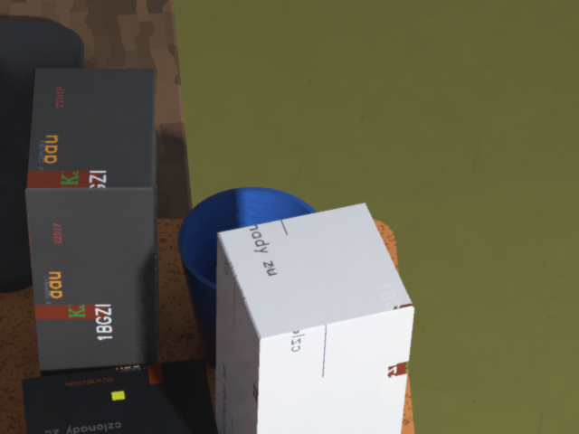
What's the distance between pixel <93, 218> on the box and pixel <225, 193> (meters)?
Around 0.141 m

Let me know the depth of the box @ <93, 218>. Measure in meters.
Around 0.994 m

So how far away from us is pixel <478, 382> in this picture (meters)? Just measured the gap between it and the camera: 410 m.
It looks closer to 2.062 m, so I'd double-check that 410 m.

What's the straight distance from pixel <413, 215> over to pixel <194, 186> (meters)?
Around 0.231 m

